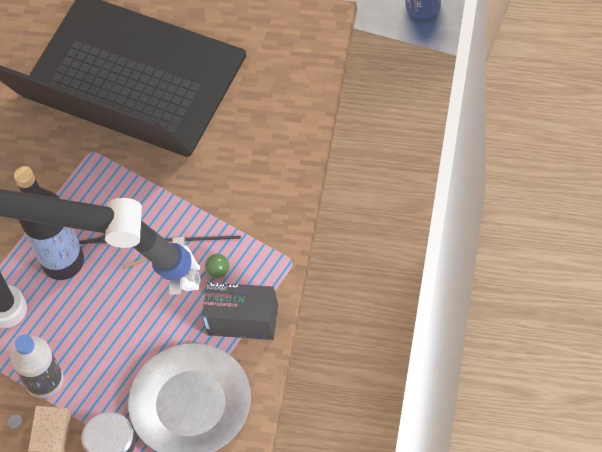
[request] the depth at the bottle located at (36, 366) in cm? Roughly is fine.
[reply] 284 cm
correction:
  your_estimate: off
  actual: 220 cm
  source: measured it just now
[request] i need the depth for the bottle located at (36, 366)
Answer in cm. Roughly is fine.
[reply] 220 cm
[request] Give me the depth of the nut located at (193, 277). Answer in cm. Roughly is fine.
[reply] 224 cm
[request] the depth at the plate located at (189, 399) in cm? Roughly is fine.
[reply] 225 cm
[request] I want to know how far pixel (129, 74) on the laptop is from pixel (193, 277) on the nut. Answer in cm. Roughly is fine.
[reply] 39 cm
